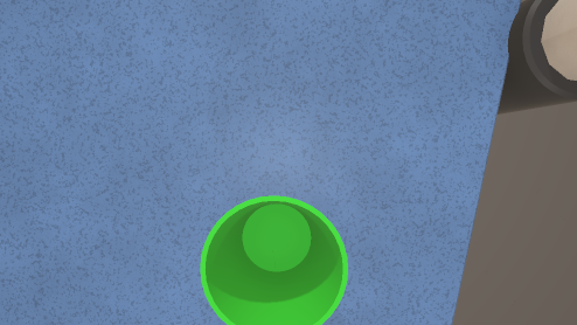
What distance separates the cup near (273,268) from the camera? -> 28.1 centimetres
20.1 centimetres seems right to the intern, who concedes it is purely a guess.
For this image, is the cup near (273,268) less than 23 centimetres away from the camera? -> no
